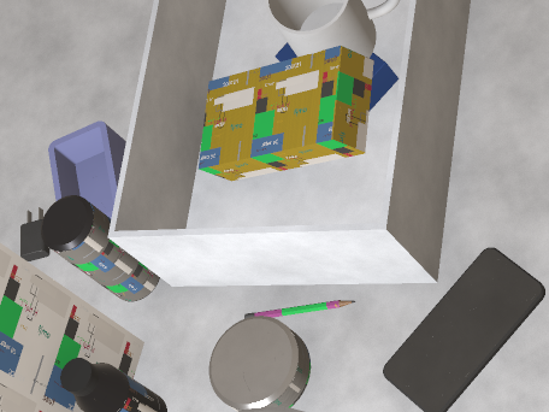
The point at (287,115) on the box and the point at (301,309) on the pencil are 0.17 meters apart.
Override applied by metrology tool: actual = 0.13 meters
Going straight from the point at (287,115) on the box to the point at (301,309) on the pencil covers 0.13 meters.
